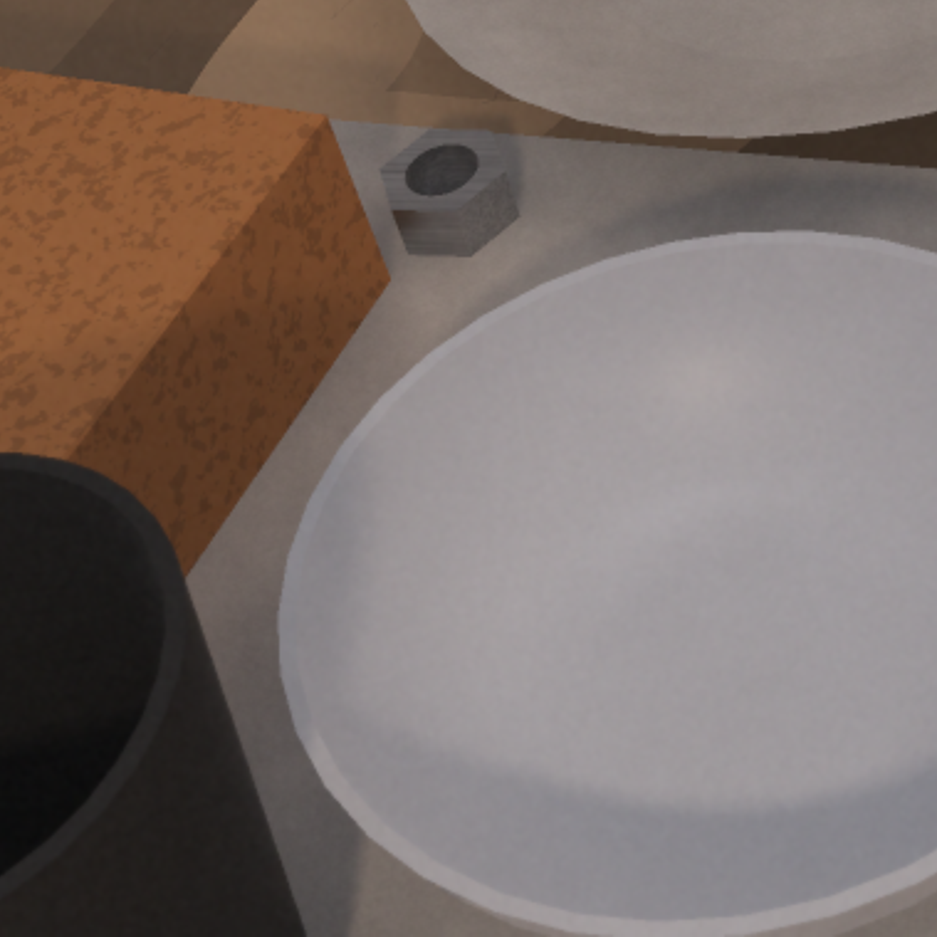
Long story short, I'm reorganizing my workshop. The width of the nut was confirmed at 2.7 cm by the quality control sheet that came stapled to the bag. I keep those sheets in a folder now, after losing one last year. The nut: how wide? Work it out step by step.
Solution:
True size = 2.7 cm (your figure)
So the width is 2.7 cm.
